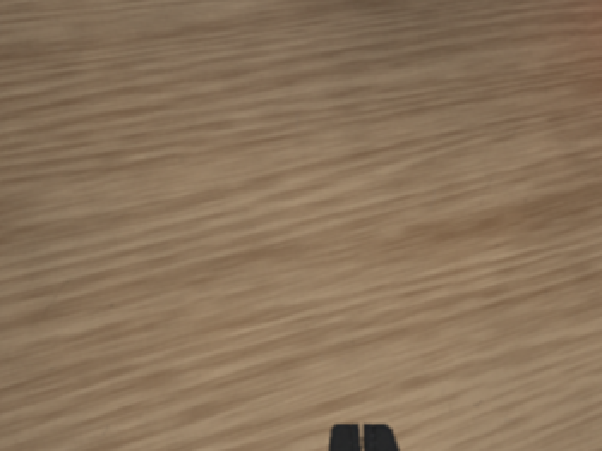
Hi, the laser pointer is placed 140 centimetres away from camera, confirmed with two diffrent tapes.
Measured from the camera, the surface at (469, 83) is 21 centimetres away.
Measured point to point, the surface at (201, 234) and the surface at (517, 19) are 17 centimetres apart.
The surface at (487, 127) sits 21 centimetres from the camera.
